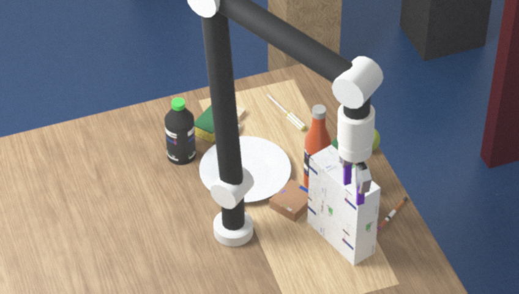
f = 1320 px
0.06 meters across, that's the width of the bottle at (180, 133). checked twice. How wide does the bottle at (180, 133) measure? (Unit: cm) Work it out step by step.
Real size = 6.0 cm (from the question)
Answer: 6.0 cm
